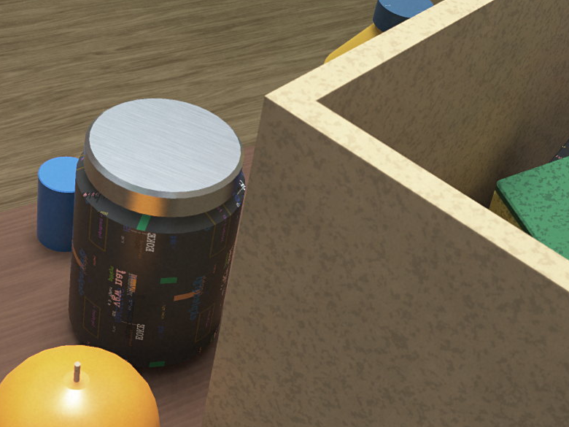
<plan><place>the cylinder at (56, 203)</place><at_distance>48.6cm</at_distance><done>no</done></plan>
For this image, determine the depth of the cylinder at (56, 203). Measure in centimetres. 56.4
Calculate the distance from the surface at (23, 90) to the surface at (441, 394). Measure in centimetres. 169.1
